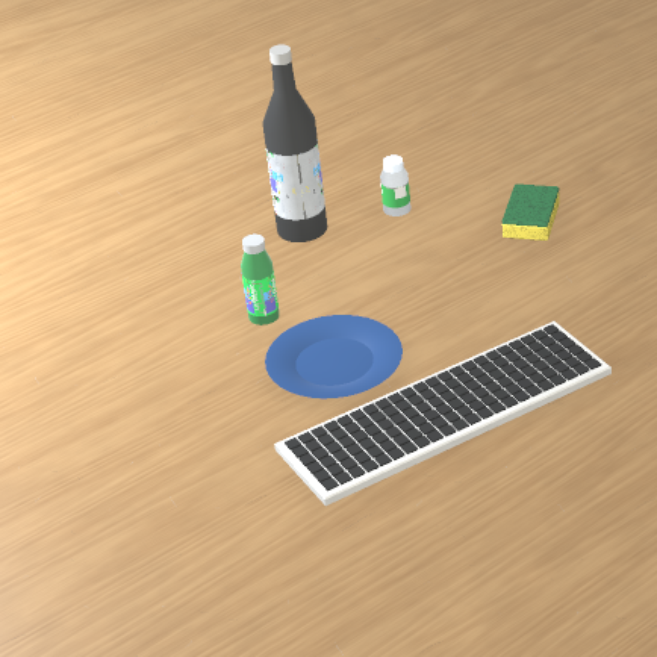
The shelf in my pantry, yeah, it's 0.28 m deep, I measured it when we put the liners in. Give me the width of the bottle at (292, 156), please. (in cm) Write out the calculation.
Depth: about 253.9 cm
Edge pixels: (267, 146), (316, 140)
Apparent size = sqrt((316 - 267)^2 + (146 - 140)^2) = 49 px
Focal length: about 1760 px
True size = depth * apparent size / focal length = 253.9 * 49 / 1760 = 7.1 cm
